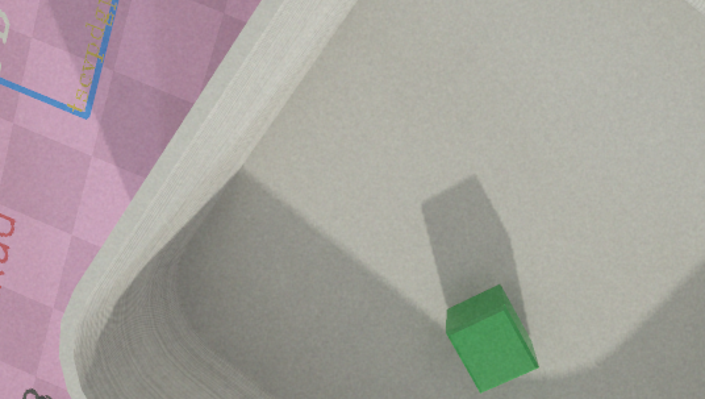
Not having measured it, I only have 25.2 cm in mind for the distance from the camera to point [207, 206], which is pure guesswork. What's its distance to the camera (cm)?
23.3
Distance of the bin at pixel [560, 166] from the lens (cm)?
21.7
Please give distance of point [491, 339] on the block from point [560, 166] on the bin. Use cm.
6.9
